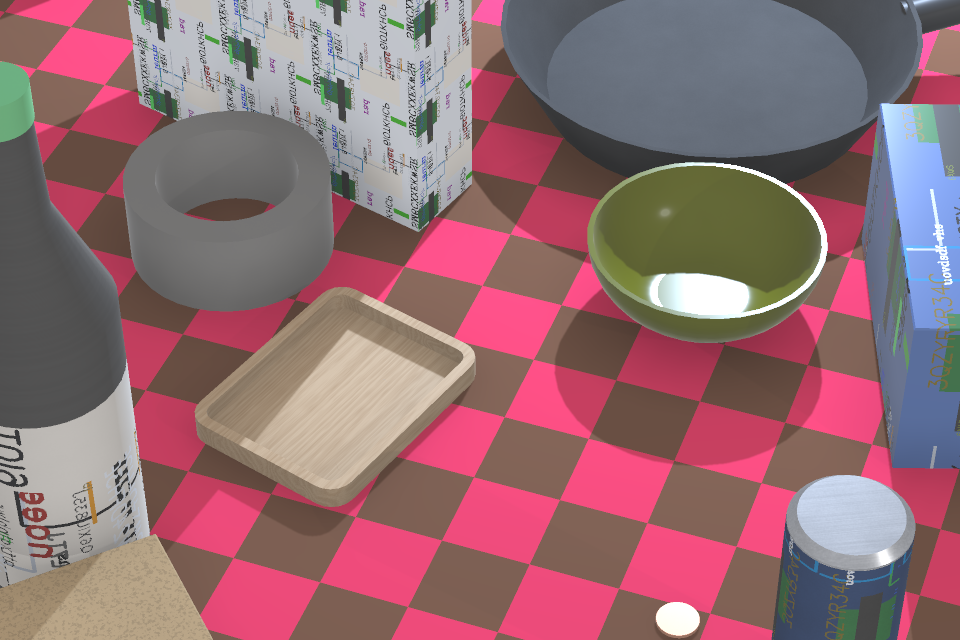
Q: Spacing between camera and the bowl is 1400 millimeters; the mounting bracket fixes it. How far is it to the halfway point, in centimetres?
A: 70
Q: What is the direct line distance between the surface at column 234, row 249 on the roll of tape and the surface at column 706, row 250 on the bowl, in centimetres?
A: 26.2
